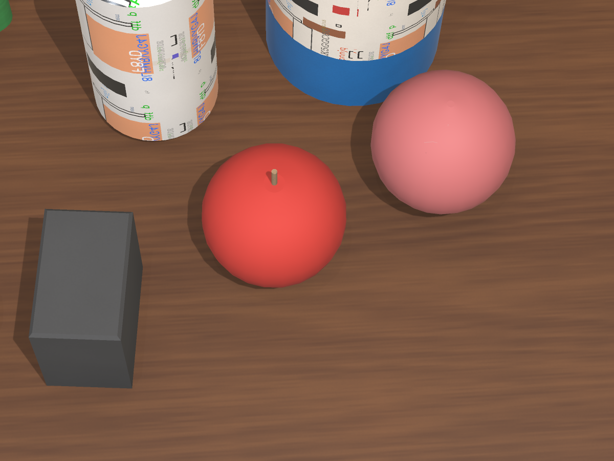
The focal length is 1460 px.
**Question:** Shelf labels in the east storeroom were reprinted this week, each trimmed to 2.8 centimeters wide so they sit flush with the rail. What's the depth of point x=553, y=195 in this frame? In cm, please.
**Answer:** 70.1

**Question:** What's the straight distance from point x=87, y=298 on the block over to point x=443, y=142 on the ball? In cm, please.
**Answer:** 16.9

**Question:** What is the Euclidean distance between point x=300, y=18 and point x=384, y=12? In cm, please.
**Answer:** 4.2

